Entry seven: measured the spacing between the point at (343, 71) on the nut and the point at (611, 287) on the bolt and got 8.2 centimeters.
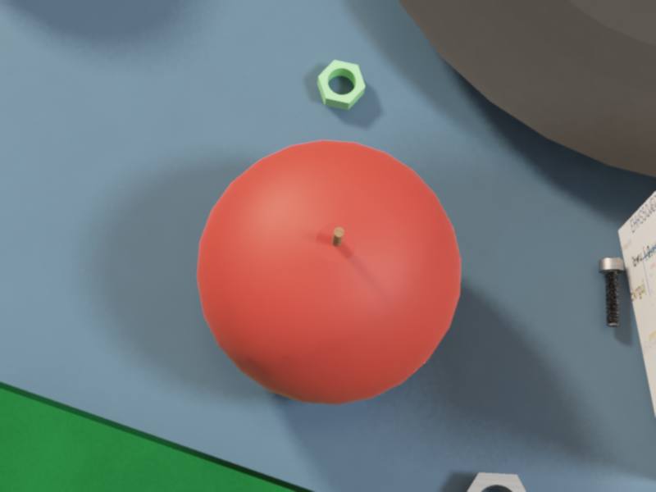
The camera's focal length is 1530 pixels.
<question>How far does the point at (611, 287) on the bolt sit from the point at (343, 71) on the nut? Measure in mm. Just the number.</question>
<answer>82</answer>
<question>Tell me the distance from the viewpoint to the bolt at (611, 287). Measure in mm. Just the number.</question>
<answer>358</answer>
